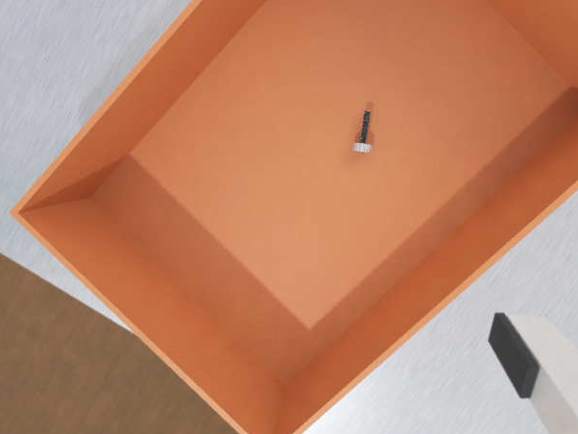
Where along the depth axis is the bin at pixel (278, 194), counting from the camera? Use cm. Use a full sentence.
The depth of the bin at pixel (278, 194) is 32.1 centimetres.

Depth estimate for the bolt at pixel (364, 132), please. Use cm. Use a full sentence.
Seen from the camera, the bolt at pixel (364, 132) lies at a depth of 30.2 centimetres.

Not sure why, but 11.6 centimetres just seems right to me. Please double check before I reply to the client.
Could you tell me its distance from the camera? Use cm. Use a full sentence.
The bolt at pixel (364, 132) sits 30.2 centimetres from the camera.

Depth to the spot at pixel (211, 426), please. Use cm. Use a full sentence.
The depth at the spot at pixel (211, 426) is 130.4 centimetres.

